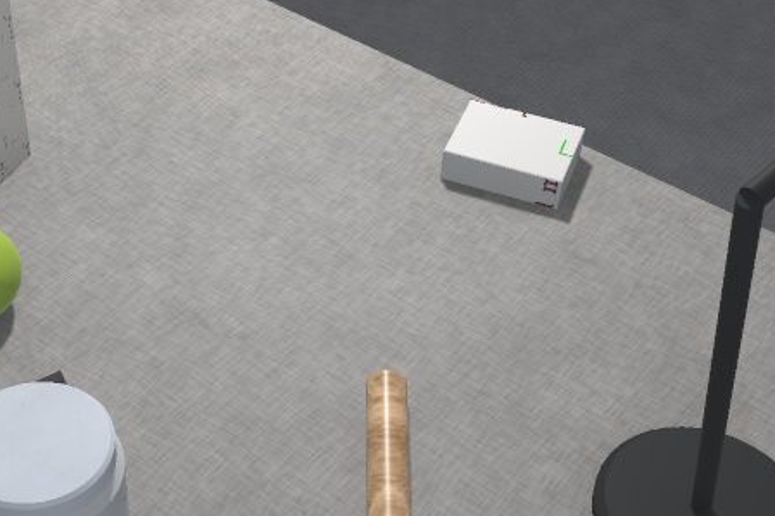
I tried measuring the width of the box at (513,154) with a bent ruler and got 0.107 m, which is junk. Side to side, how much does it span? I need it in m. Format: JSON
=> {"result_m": 0.087}
